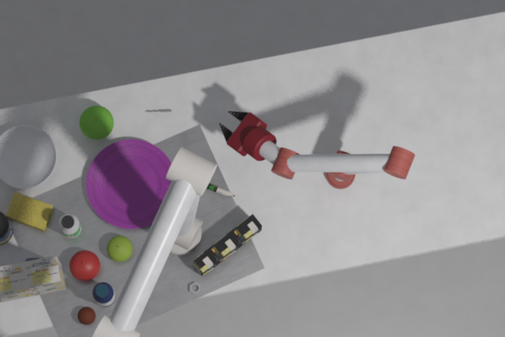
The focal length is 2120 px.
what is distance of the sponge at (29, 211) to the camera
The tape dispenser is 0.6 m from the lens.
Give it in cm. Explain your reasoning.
Real span ≈ 10.1 cm
Opposite edges: (9, 204), (49, 219)
Span in pixels = √((49 − 9)² + (219 − 204)²) = 43 px
Depth = focal length × real span / span in pixels = 2120 × 10.1 / 43 = 498.0 cm
